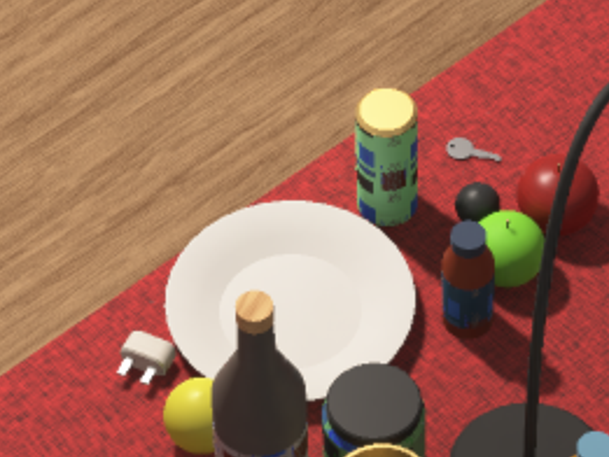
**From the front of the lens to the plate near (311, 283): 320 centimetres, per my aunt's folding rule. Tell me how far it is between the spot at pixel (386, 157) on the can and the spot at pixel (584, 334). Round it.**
18 centimetres

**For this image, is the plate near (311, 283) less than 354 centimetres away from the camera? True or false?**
true

